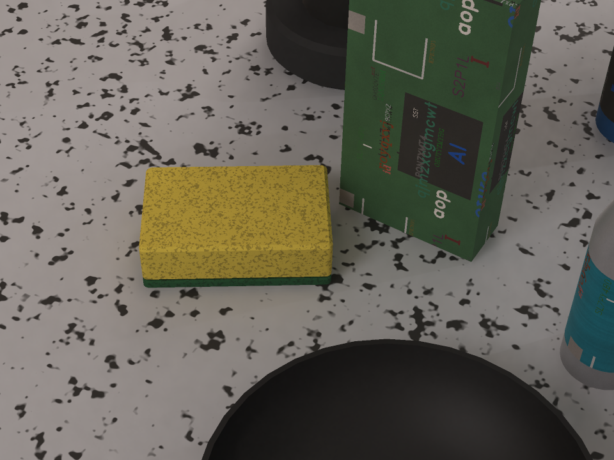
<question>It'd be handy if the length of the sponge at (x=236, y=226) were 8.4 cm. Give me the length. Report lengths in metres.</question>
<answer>Around 0.107 metres long.</answer>
